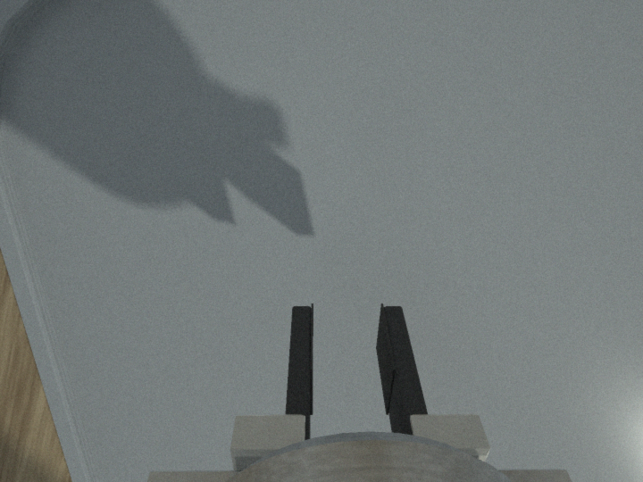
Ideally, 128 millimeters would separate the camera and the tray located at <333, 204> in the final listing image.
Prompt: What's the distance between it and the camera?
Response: That's 163 millimeters.

